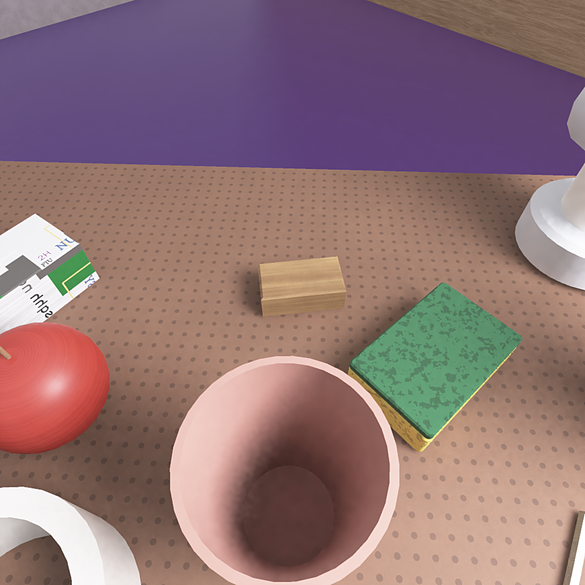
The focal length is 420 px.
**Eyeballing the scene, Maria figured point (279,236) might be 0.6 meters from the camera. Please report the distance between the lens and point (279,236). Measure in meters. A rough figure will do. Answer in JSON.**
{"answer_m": 0.34}

